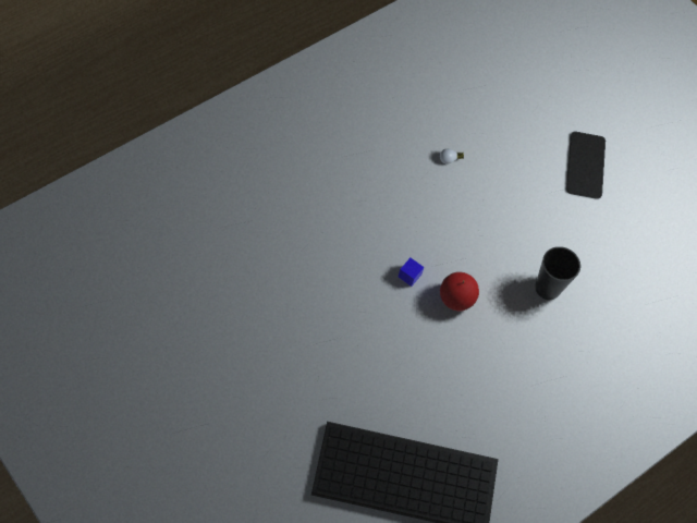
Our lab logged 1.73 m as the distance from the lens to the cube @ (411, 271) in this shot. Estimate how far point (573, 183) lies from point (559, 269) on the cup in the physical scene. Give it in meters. Straight line: 0.18 m.
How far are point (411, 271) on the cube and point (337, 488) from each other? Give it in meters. 0.35 m
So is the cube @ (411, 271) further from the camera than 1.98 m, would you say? no
